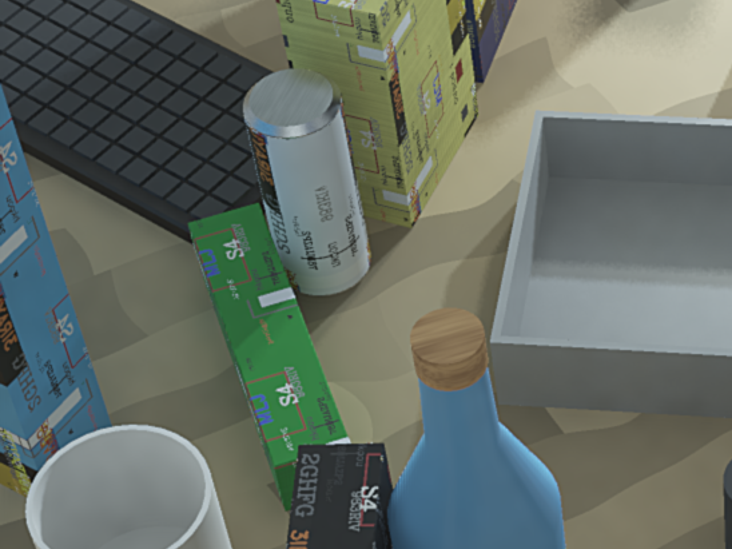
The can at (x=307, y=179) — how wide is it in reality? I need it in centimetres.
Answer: 5 centimeters
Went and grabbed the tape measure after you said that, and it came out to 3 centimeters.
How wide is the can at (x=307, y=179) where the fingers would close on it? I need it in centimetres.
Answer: 3 centimeters
